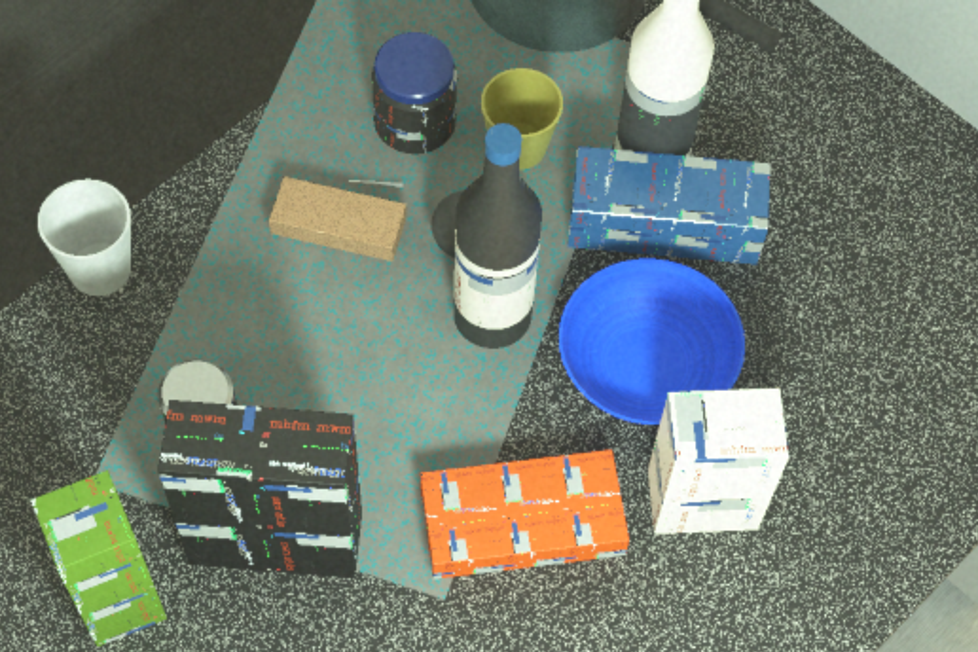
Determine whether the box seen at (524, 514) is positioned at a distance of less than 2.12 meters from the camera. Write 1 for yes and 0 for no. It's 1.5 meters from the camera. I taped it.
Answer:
1
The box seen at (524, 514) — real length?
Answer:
about 0.16 meters
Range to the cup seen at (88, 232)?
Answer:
about 1.62 meters
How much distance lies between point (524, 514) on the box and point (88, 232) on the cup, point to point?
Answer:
about 0.46 meters
